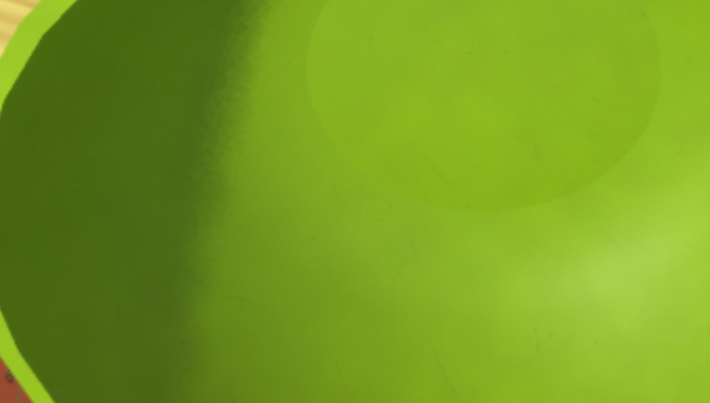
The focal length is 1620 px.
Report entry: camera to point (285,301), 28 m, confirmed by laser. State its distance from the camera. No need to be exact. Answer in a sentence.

28 m can't be right. It looks like about 28 cm.

